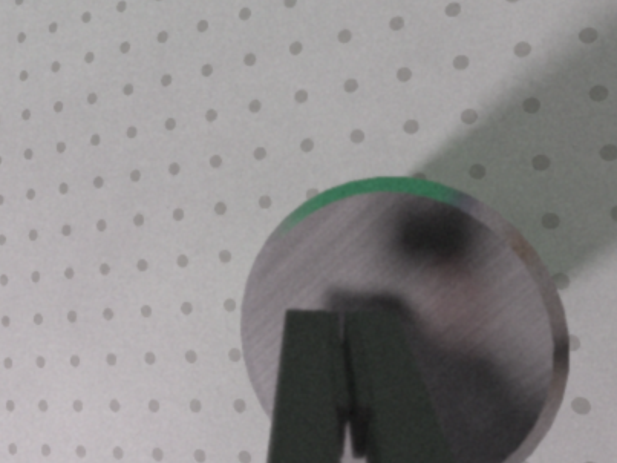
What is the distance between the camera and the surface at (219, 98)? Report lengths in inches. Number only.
9.1

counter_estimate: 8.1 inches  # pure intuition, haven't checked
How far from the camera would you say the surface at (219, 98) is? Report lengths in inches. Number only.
9.1

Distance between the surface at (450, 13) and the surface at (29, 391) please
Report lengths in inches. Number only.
12.2

